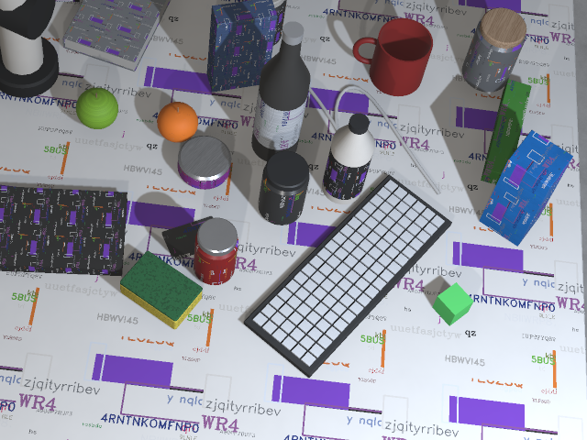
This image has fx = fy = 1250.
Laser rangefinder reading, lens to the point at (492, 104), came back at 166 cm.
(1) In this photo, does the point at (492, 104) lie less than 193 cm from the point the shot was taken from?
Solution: Yes
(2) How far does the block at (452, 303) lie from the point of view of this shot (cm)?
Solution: 147 cm from the camera.
